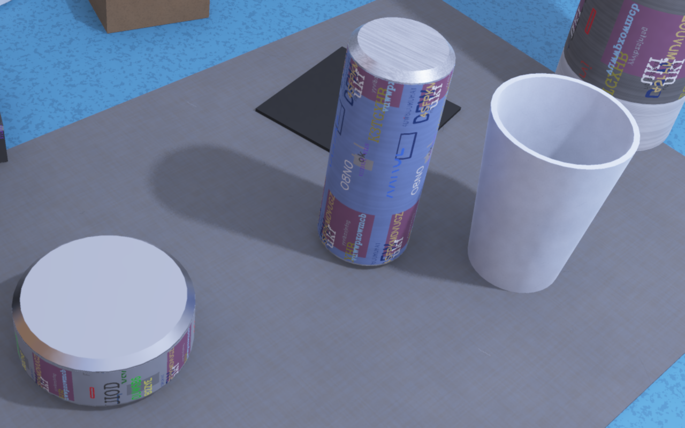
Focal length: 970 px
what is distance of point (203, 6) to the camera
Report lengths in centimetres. 69.5 centimetres.
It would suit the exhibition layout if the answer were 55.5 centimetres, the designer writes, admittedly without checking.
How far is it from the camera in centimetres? 69.5 centimetres.
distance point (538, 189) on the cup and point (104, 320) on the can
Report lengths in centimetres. 21.9 centimetres.
